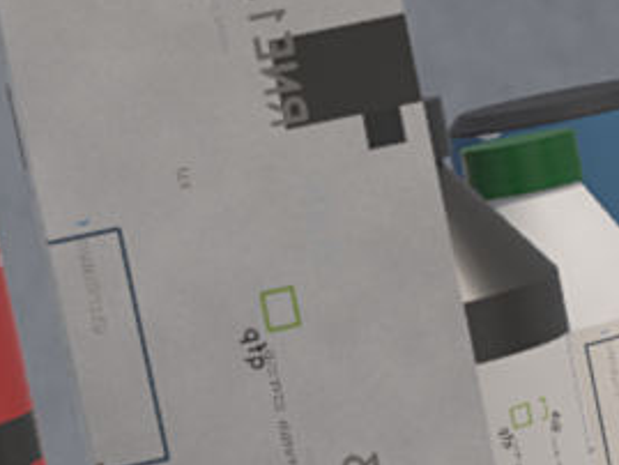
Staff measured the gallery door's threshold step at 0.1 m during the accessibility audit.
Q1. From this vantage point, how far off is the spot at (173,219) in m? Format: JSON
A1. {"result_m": 0.6}

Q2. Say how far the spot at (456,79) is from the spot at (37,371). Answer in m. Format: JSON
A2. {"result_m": 1.24}

